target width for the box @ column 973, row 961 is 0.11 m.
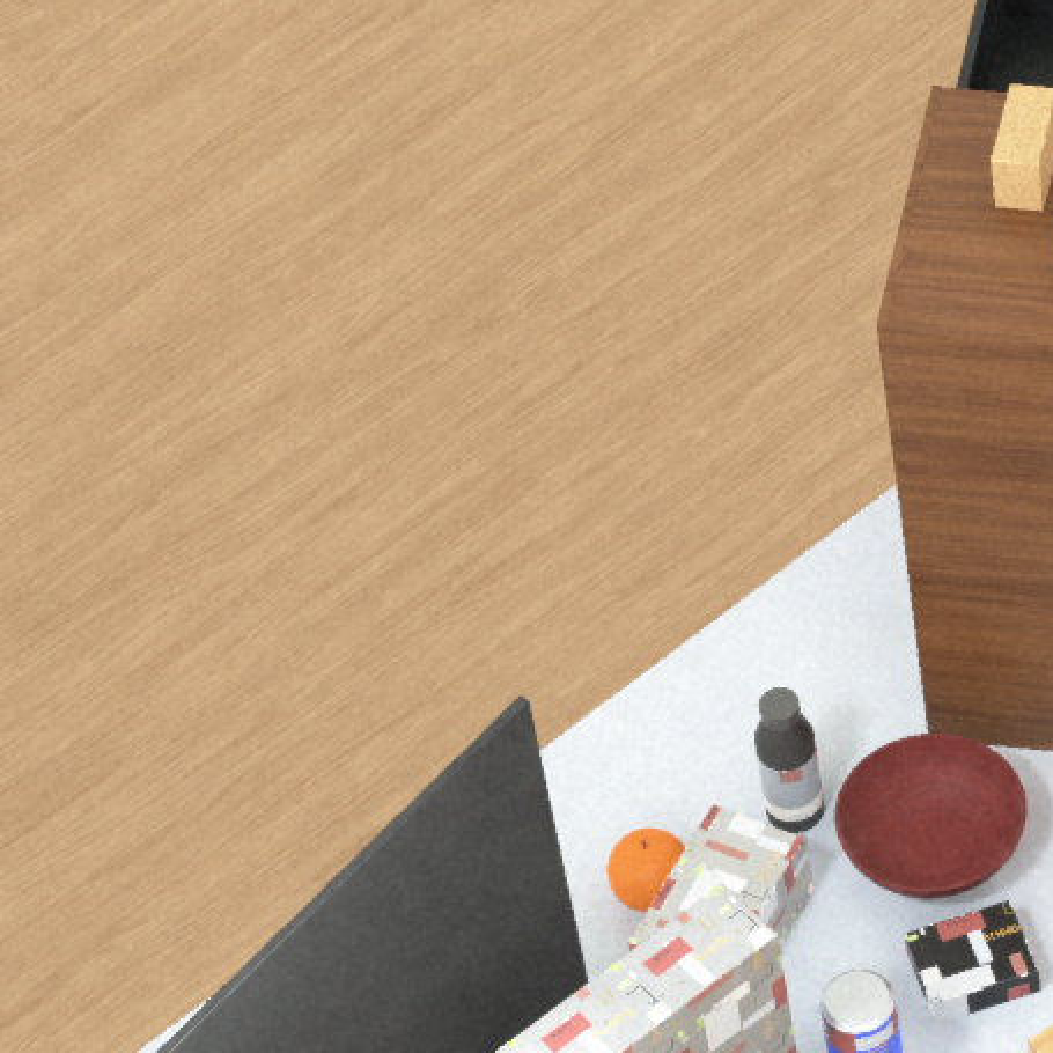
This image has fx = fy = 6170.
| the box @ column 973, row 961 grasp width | 0.08 m |
